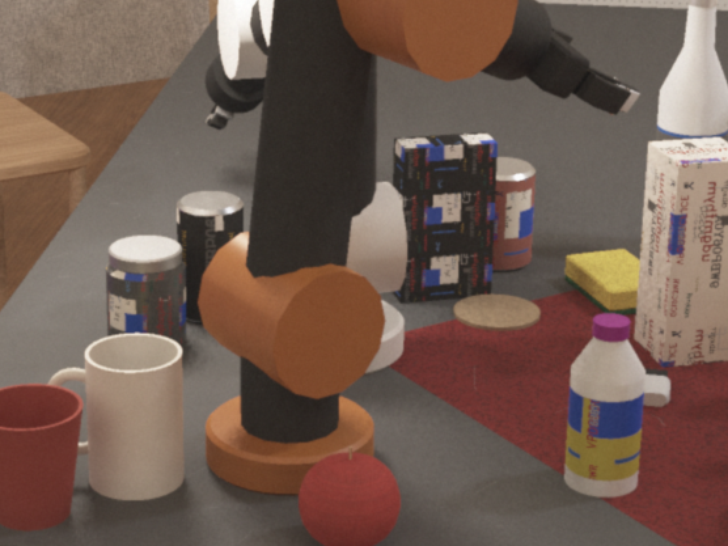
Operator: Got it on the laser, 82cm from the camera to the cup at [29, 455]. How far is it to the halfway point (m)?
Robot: 0.41 m
